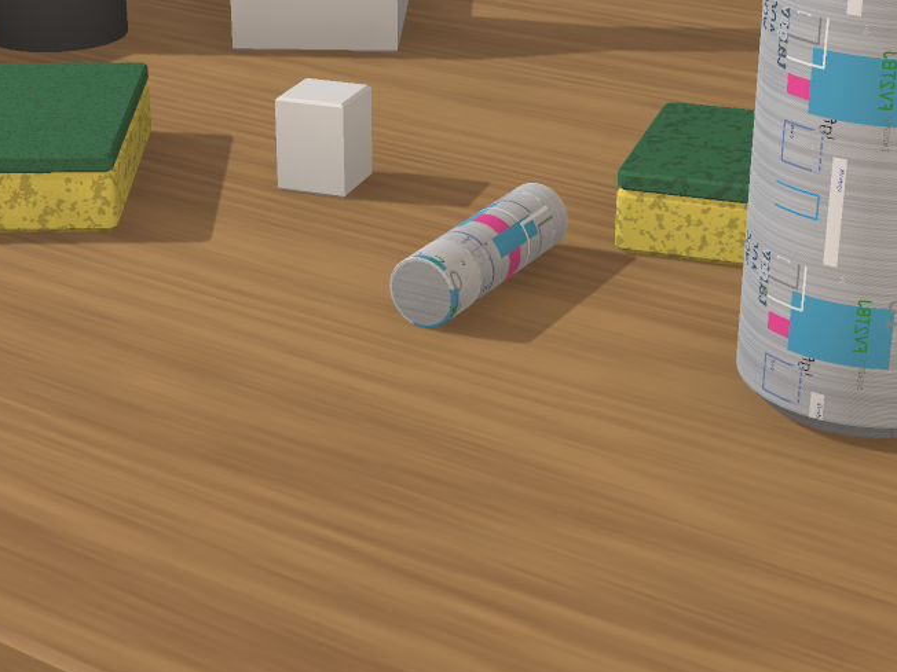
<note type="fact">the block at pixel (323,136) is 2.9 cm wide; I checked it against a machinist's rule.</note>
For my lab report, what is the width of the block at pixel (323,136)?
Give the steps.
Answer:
Actual size ~ 2.9 cm (as stated)
Answer: 2.9 cm
